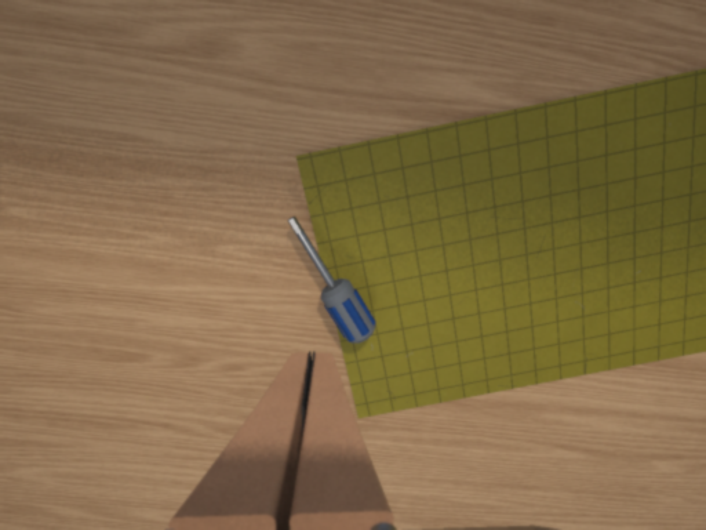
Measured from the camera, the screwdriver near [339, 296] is 10 inches away.
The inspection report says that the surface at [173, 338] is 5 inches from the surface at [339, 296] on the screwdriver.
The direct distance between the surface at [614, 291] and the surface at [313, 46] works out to 10 inches.
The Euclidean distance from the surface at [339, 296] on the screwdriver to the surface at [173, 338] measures 5 inches.
